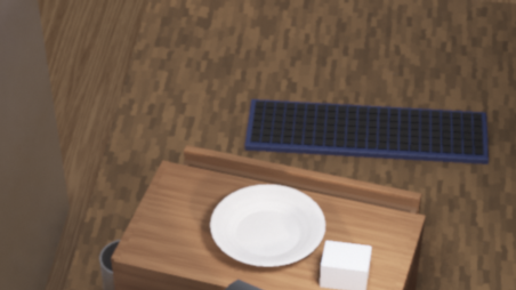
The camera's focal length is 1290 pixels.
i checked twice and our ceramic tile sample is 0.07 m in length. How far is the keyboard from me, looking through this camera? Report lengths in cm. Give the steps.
Actual size ≈ 42.9 cm
Endpoints: (248, 124), (486, 138)
Size in the image = √((486 - 248)² + (138 - 124)²) = 238 px
Distance = focal length × actual size / size in the image = 1290 × 42.9 / 238 = 232.5 cm
